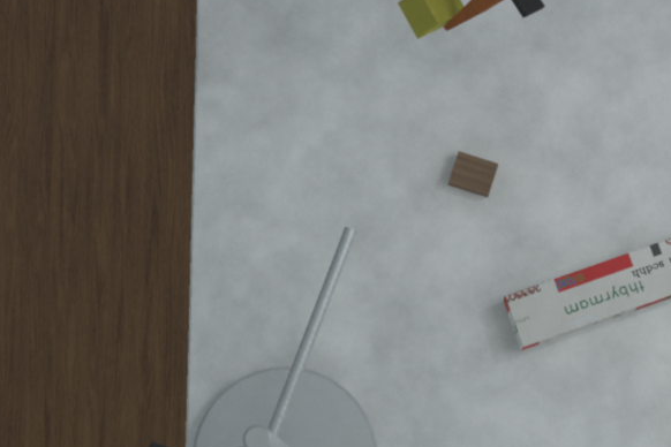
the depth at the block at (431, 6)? around 1.86 m
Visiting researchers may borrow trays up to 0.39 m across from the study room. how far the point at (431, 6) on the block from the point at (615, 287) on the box around 0.31 m
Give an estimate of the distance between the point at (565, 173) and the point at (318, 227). around 0.22 m
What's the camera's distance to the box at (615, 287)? around 1.99 m
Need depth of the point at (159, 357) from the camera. around 2.93 m
